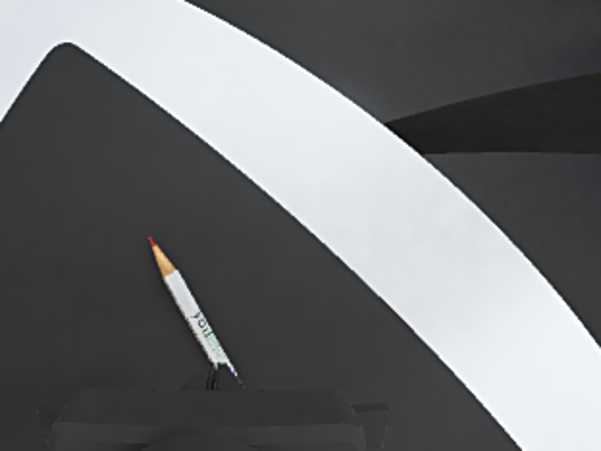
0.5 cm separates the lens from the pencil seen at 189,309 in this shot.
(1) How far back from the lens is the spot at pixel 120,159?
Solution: 21.7 cm
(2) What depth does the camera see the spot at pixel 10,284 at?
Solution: 21.4 cm
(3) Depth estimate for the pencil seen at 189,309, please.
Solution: I think there's been a mix-up: it looks like 22.4 cm, not 0.5 cm.
